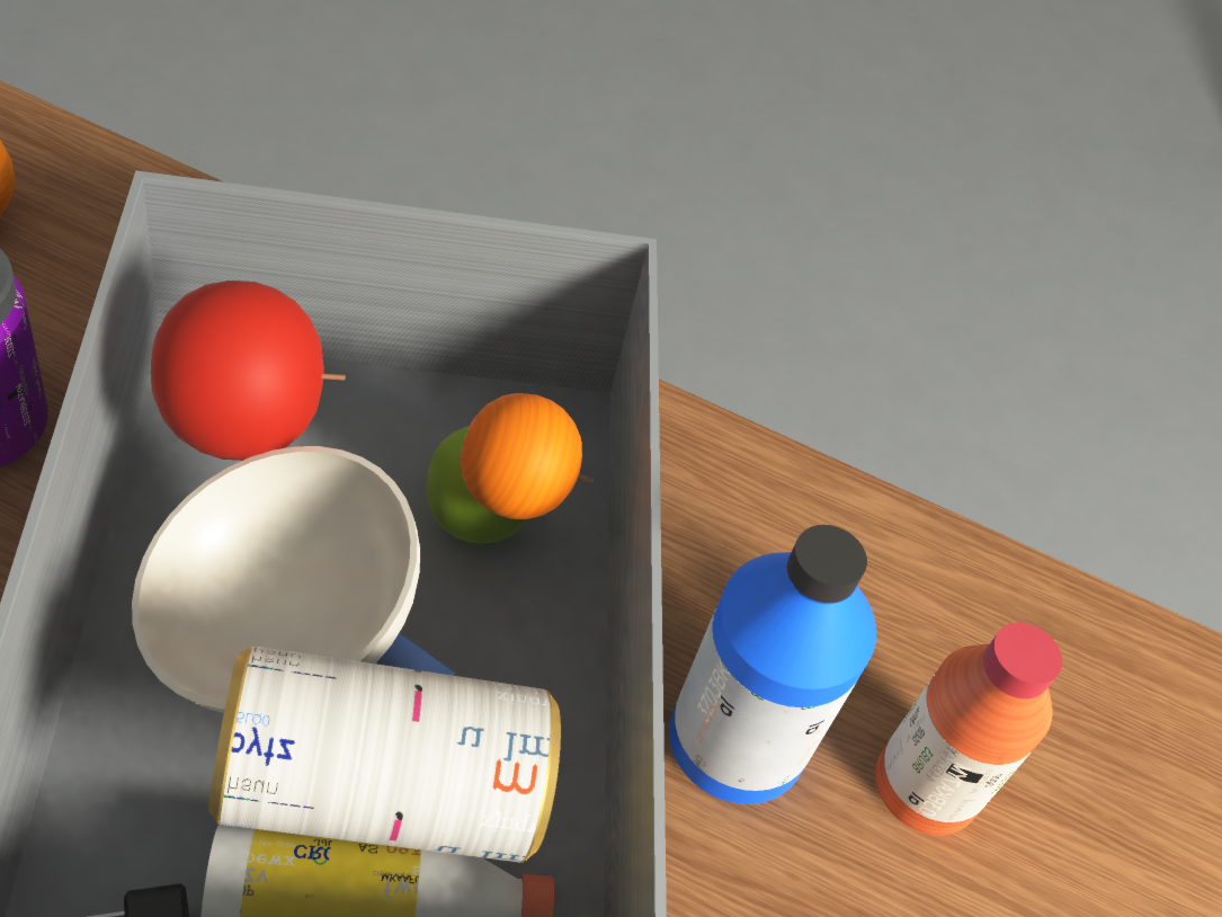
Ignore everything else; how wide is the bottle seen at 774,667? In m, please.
0.066 metres
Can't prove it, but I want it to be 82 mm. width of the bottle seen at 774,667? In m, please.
0.066 metres
